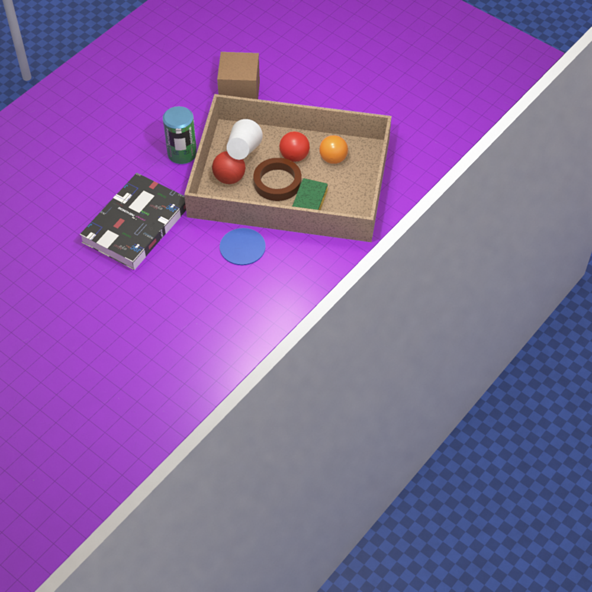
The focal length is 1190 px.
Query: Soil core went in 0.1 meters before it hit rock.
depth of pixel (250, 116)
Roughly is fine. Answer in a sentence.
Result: Seen from the camera, pixel (250, 116) lies at a depth of 2.7 meters.
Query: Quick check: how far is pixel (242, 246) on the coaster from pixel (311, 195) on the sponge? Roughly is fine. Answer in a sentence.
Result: Pixel (242, 246) on the coaster and pixel (311, 195) on the sponge are 0.2 meters apart.
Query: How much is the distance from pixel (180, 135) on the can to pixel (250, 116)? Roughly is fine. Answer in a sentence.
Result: The segment joining pixel (180, 135) on the can and pixel (250, 116) has a length of 0.2 meters.
